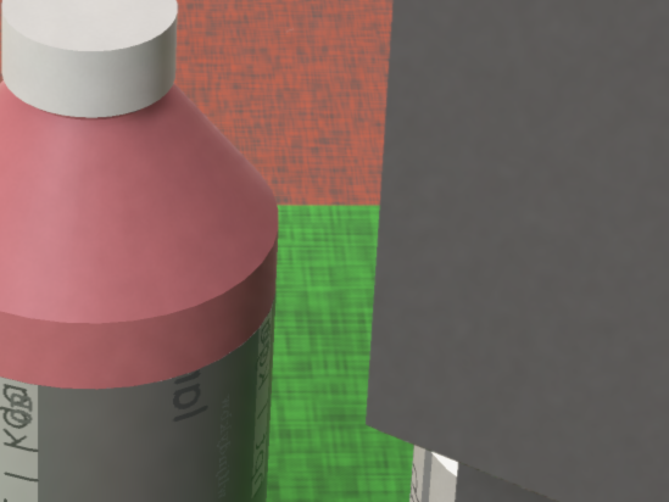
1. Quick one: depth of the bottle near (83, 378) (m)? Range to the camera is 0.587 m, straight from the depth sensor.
0.587 m
